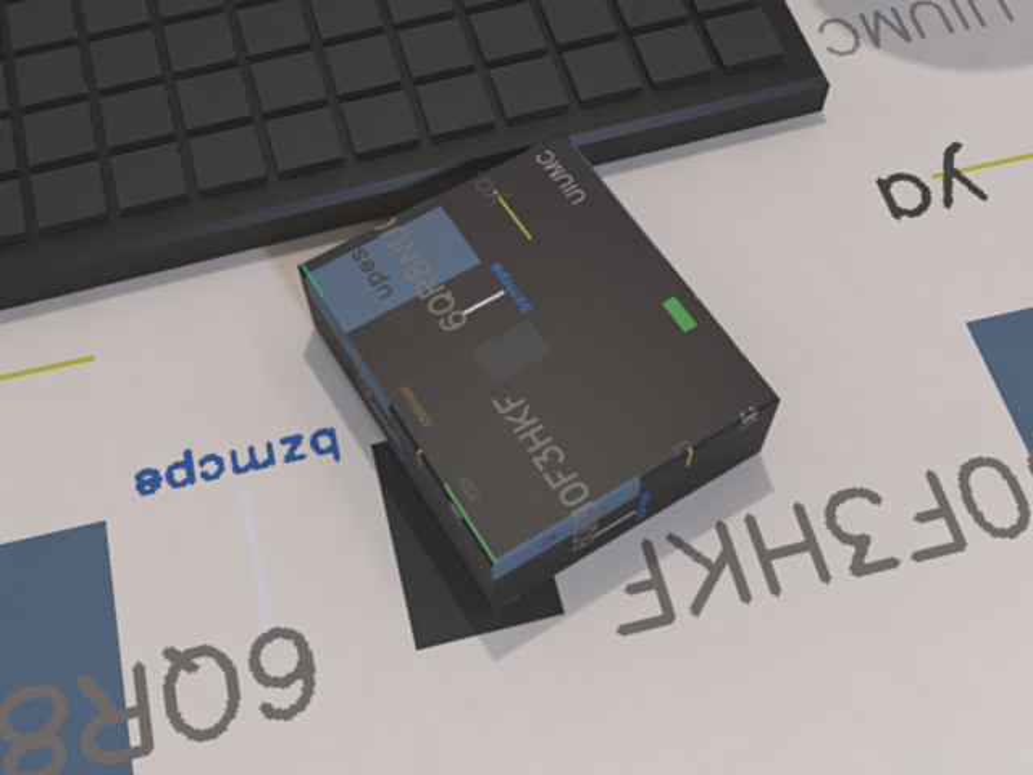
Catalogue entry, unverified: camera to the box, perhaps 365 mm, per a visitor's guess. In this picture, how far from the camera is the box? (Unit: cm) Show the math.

Actual size: about 7.3 cm
Opposite edges: (391, 446), (672, 266)
Size in pixels = sqrt((672 - 391)^2 + (446 - 266)^2) = 334 px
Focal length: about 1270 px
Depth = focal length * actual size / size in pixels = 1270 * 7.3 / 334 = 27.8 cm
